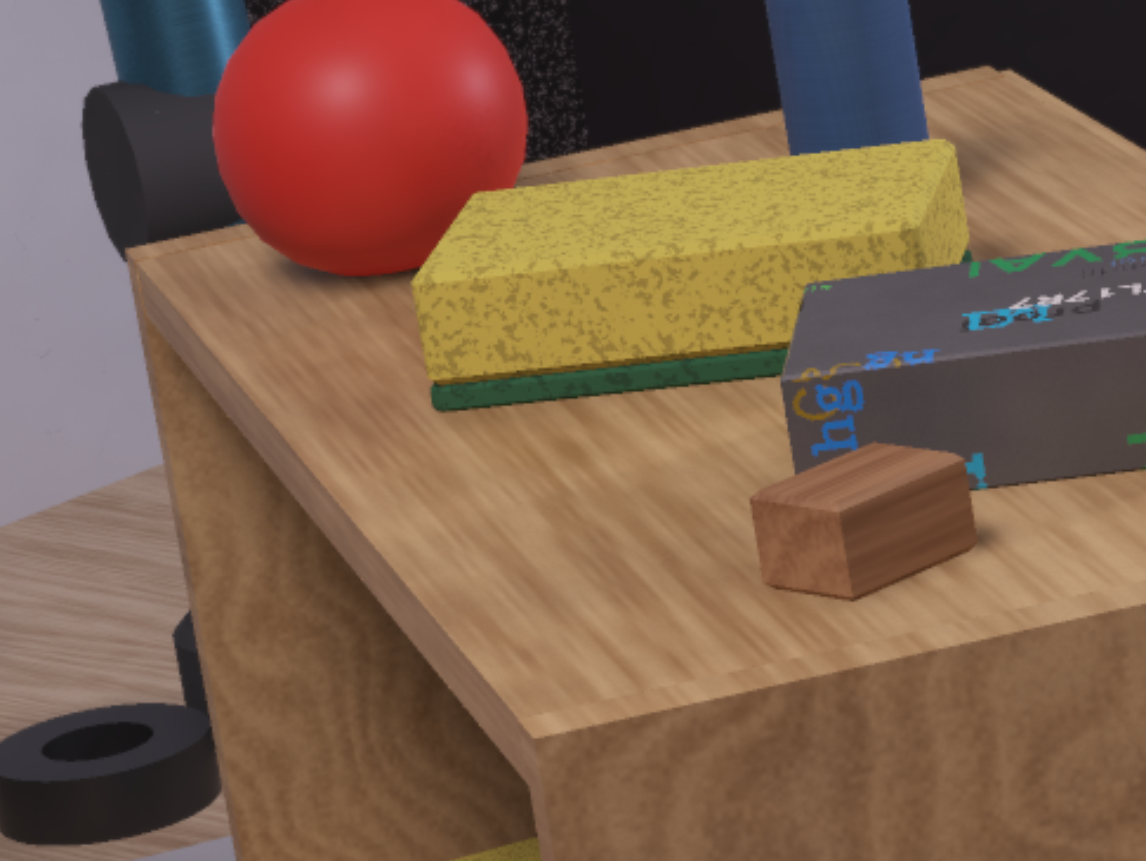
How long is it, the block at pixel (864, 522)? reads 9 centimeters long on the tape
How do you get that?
True span = 9.0 cm (your figure)
No estimate is needed, so the answer is 9.0 cm.
